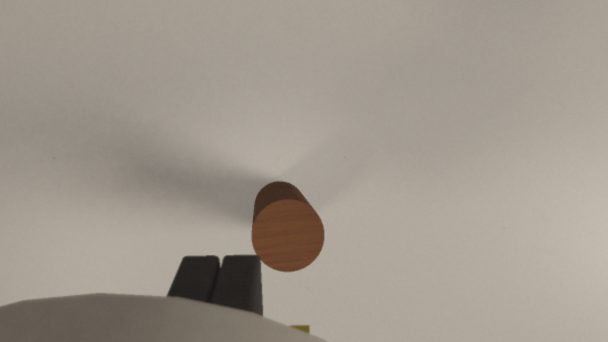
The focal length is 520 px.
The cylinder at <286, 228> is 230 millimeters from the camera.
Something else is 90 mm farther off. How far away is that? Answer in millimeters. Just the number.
320
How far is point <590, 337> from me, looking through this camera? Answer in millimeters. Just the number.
356
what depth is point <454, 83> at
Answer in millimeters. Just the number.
337
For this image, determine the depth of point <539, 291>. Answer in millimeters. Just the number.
351
